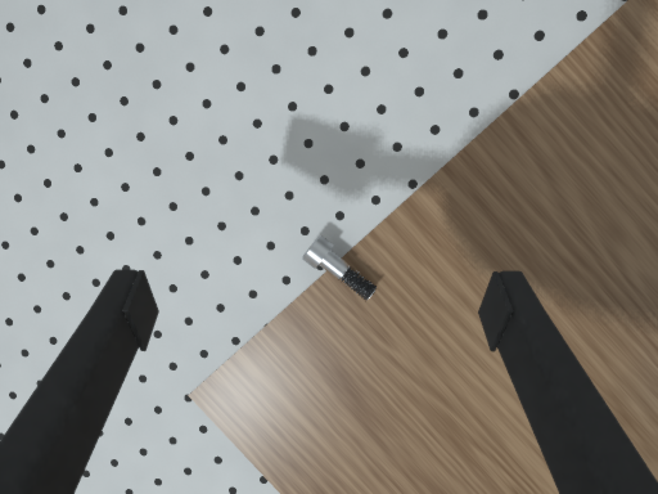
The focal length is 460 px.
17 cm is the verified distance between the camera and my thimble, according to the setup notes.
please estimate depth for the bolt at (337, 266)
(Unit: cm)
22.5 cm

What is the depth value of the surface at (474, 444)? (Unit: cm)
24.3 cm

